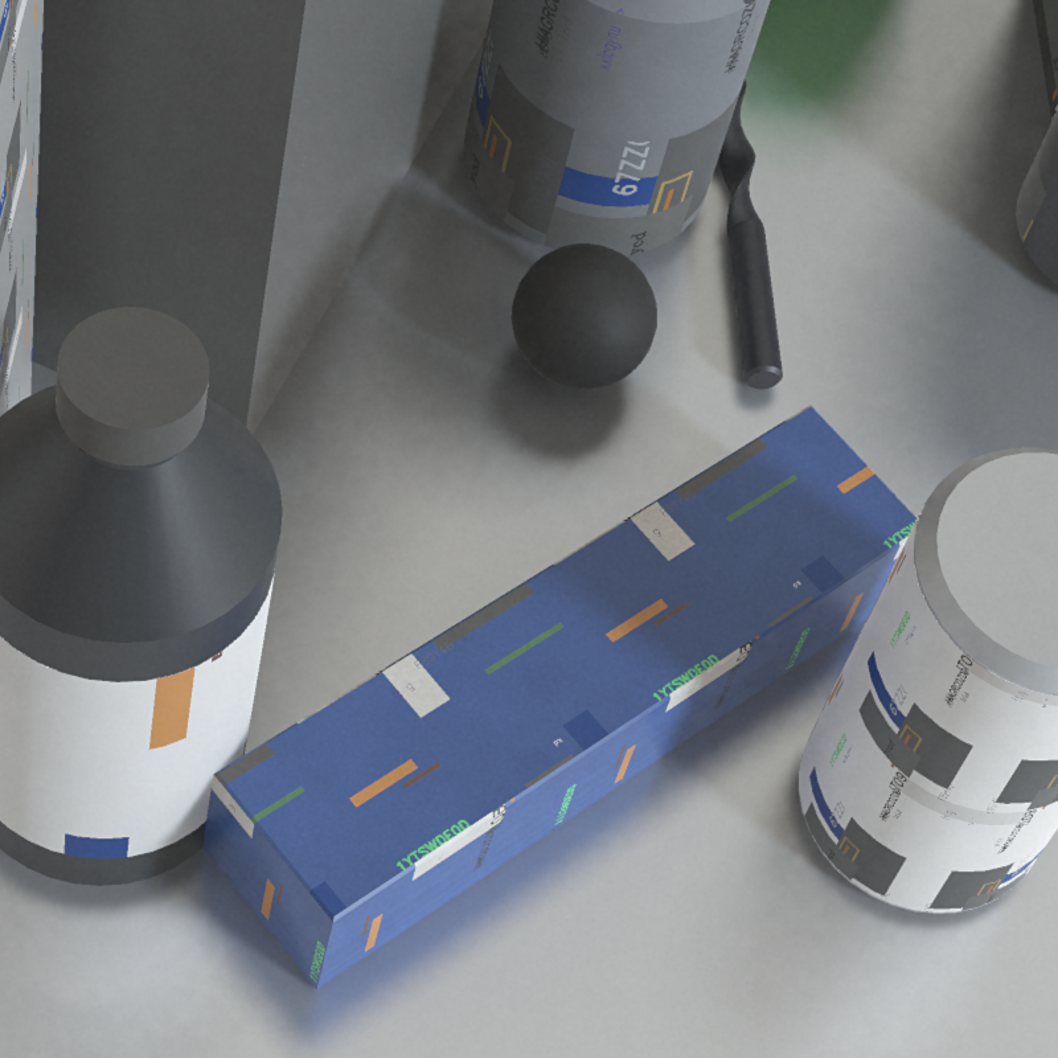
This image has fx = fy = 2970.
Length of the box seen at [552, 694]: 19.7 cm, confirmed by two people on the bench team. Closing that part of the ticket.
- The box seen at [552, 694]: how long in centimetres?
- 19.7 cm
